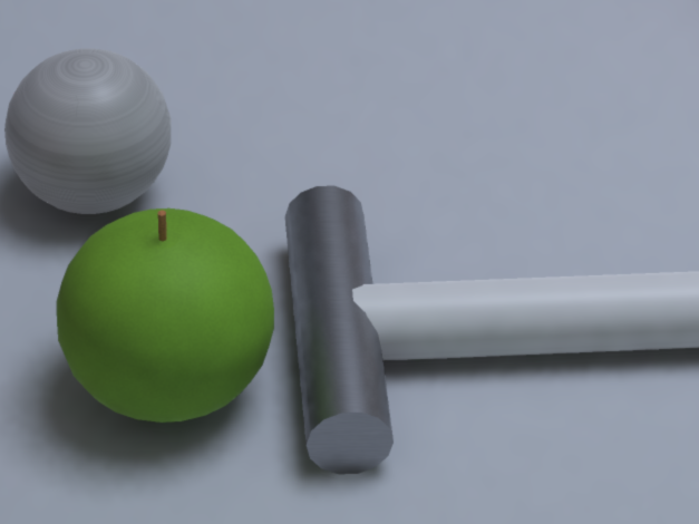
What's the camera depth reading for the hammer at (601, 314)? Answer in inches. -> 33 inches
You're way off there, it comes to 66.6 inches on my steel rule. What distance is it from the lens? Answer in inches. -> 66.6 inches
